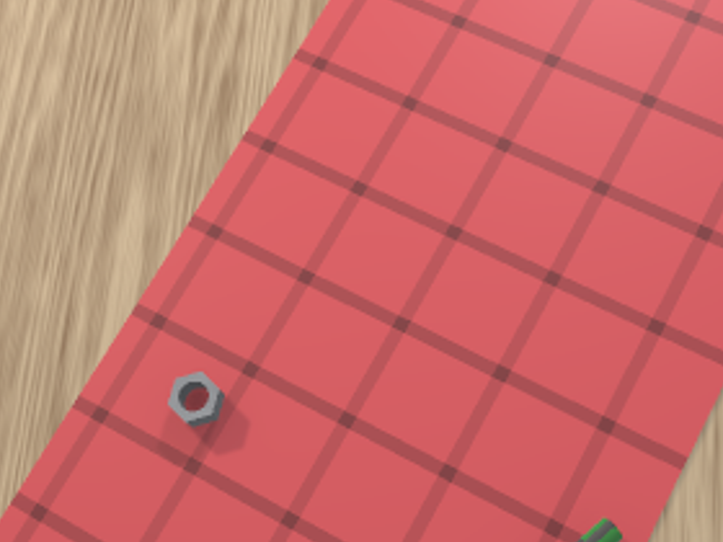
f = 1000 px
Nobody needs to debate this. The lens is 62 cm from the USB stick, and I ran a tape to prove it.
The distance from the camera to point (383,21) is 47.8 cm.
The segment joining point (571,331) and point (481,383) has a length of 4.3 cm.
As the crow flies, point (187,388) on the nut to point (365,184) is 11.9 cm.
